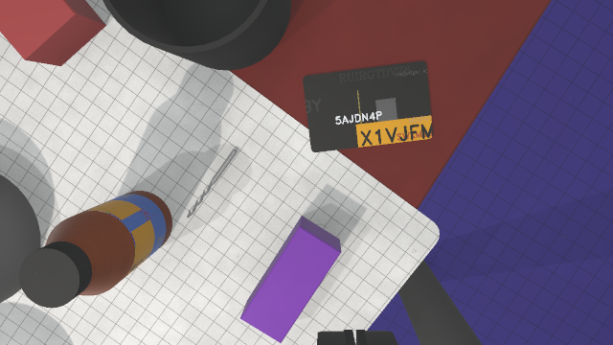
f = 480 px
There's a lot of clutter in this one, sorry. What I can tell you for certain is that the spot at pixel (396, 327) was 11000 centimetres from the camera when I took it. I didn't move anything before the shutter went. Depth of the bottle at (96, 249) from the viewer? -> 25 centimetres.
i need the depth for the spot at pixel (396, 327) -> About 122 centimetres, going by the photo. Is 11000 centimetres a typo?
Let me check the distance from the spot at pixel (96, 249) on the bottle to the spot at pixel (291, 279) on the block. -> 12 centimetres.
